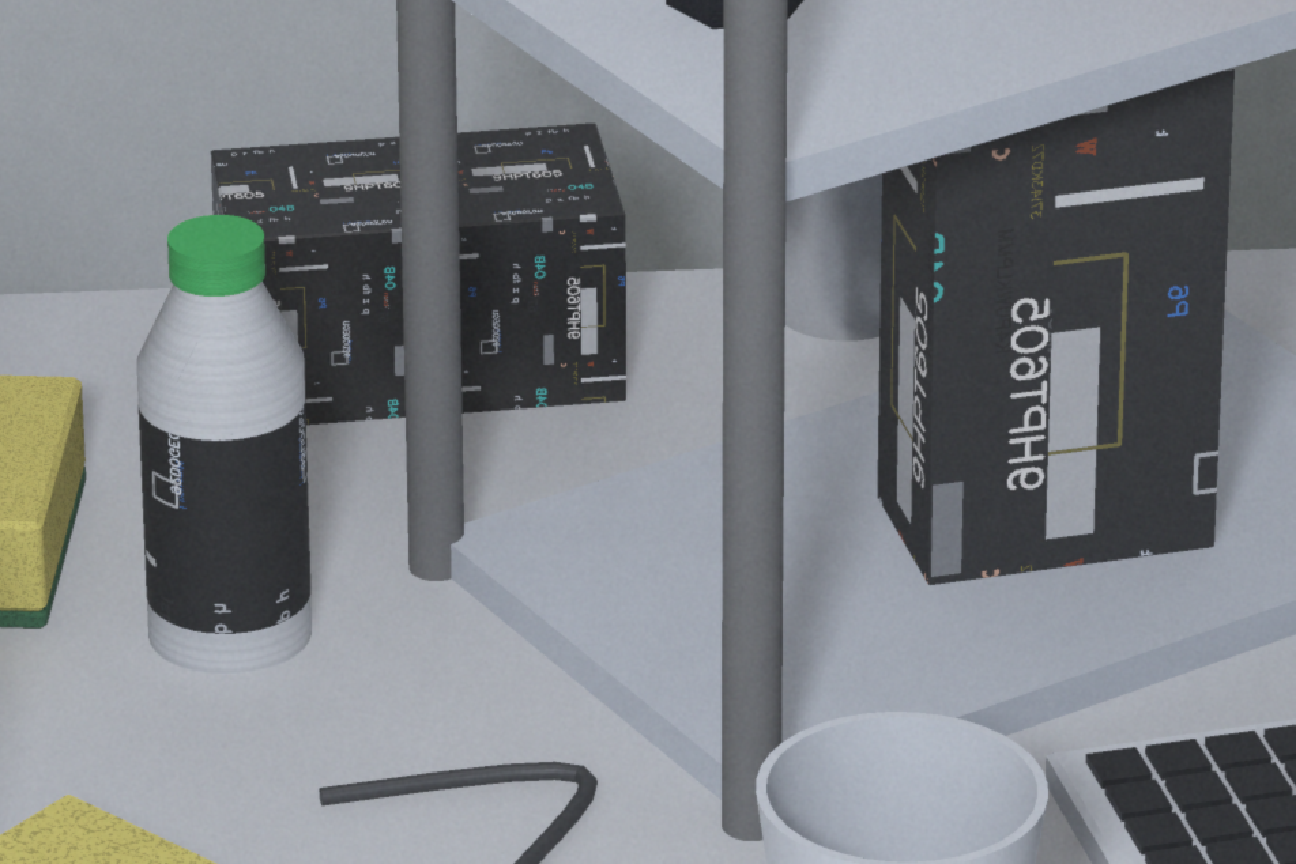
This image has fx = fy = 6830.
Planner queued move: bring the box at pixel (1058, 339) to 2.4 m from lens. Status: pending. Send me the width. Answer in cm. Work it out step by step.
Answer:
Depth ≈ 216.5 cm
Opposite edges: (879, 322), (1222, 328)
Span in pixels = √((1222 - 879)² + (328 - 322)²) = 343 px
Real span = depth × span in pixels / focal length = 216.5 × 343 / 6830 = 10.9 cm
